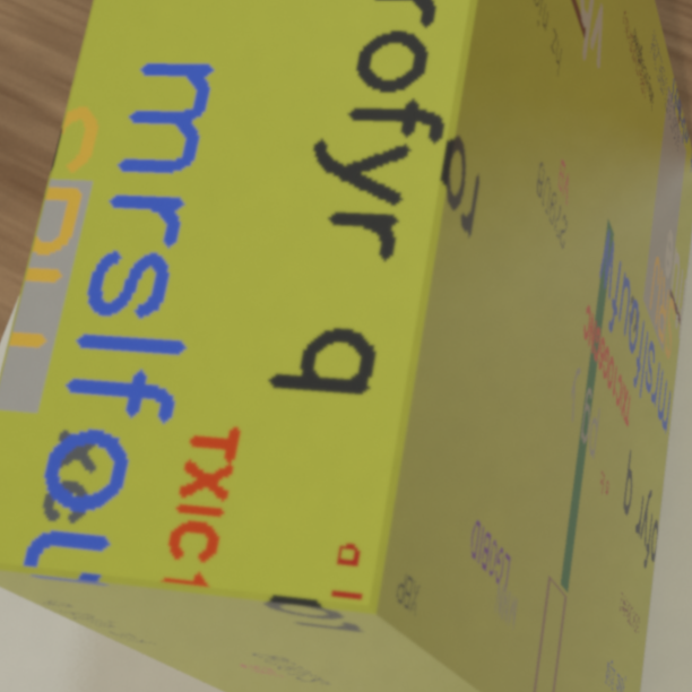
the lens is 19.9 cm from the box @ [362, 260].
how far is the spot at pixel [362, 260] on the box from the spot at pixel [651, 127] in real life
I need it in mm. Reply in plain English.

I get 146 mm.

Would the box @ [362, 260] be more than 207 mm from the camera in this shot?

no

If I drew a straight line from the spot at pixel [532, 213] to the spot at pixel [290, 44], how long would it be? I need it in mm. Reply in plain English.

It comes to 47 mm.

